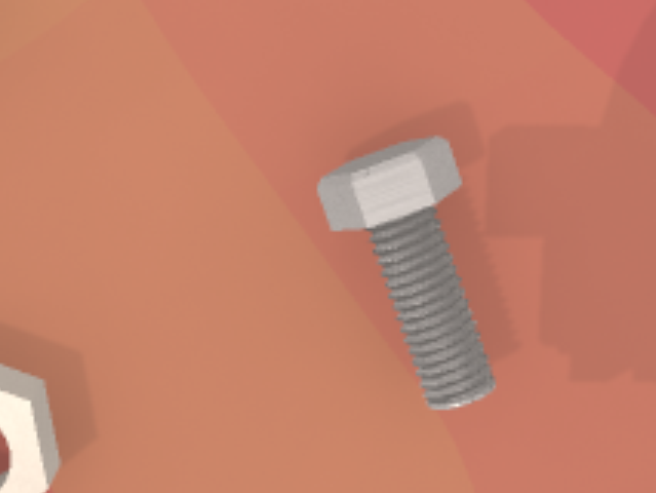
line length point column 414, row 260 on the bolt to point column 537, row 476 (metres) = 0.047
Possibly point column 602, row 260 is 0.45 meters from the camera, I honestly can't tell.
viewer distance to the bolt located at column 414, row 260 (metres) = 0.224
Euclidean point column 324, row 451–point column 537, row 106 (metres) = 0.067
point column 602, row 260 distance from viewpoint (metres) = 0.239
